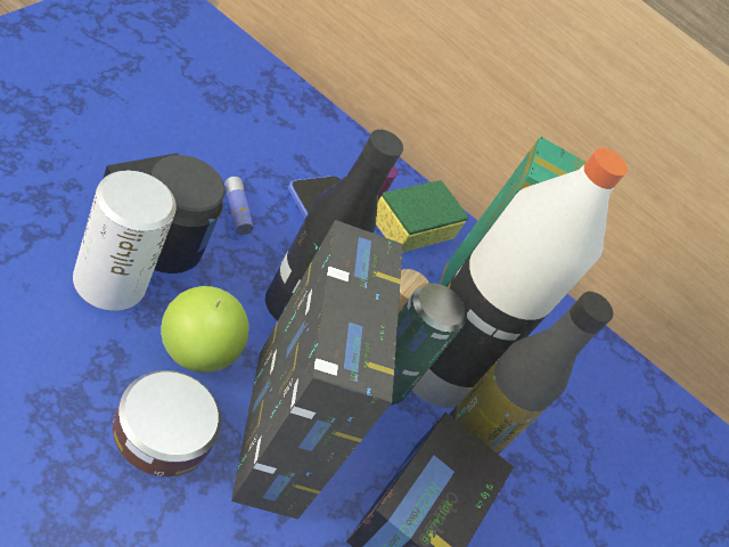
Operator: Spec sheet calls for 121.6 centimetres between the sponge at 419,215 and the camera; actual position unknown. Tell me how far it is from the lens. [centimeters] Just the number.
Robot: 103.3
